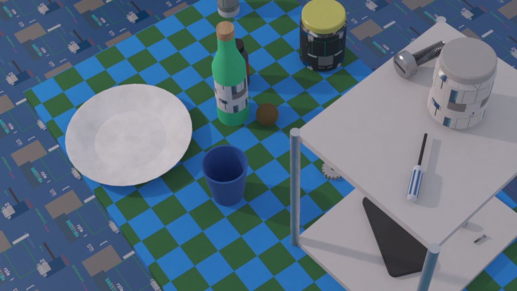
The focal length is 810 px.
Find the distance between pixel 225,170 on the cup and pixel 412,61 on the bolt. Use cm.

The distance is about 42.8 cm.

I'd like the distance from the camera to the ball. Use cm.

147.4 cm, roughly.

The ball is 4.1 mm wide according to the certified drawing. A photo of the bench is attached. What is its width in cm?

I think there's been a mix-up: it looks like 4.1 cm, not 4.1 mm.

